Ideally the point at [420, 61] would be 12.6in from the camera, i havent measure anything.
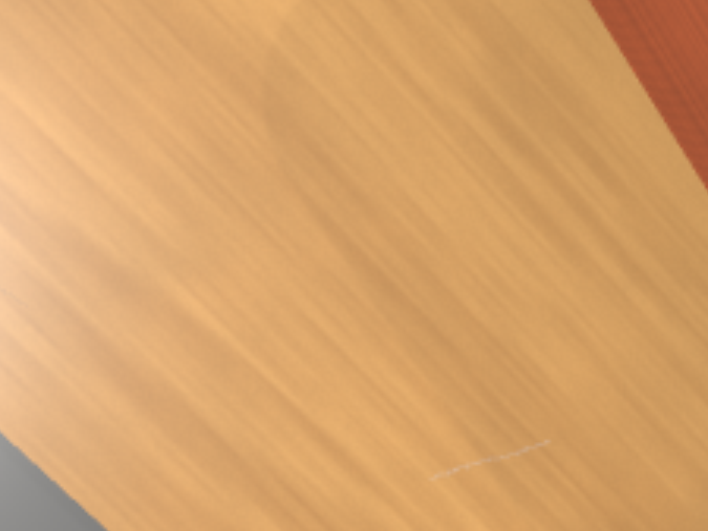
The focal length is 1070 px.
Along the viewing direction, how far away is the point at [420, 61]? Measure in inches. 7.8in
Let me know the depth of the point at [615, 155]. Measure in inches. 8.4in
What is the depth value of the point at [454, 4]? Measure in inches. 7.9in
